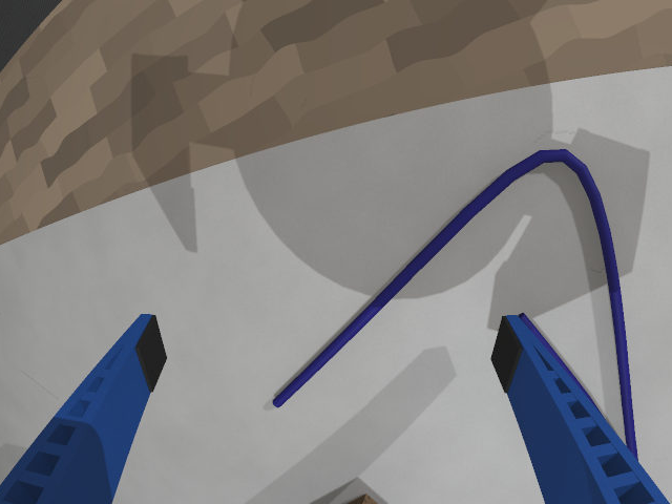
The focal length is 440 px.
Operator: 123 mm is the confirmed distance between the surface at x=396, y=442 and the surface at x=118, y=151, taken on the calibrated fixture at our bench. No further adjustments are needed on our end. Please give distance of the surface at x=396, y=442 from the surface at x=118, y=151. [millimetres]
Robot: 123 mm
